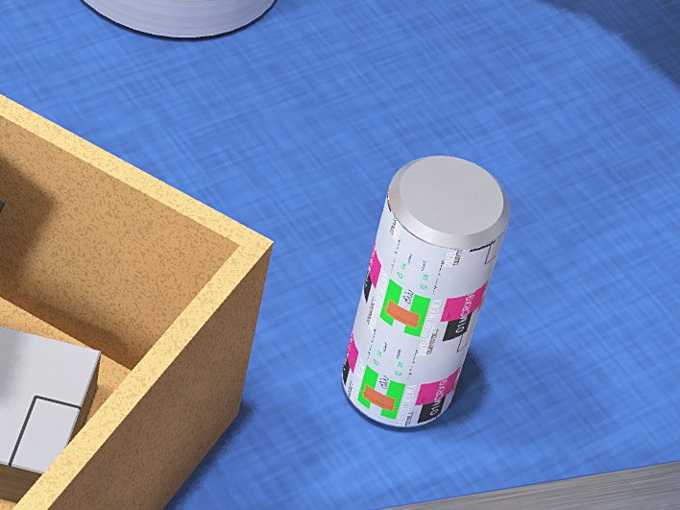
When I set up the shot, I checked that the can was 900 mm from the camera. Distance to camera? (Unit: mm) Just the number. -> 900
